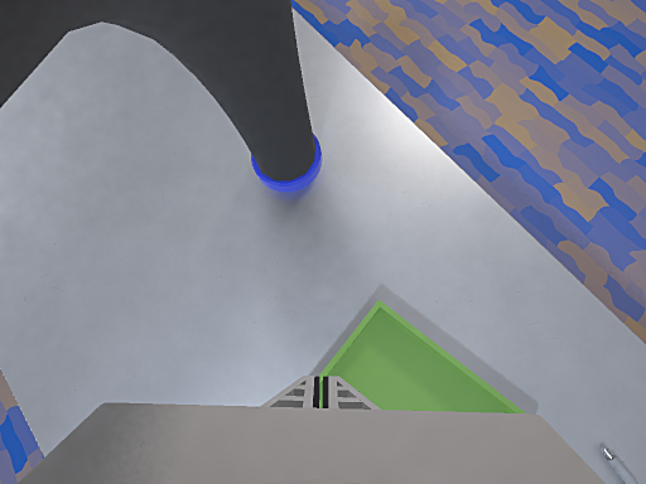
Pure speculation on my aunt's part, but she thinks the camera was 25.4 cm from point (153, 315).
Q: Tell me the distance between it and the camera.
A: about 50.5 cm
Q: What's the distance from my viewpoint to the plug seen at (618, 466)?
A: about 41 cm
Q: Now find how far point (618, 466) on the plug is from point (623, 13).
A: about 178 cm
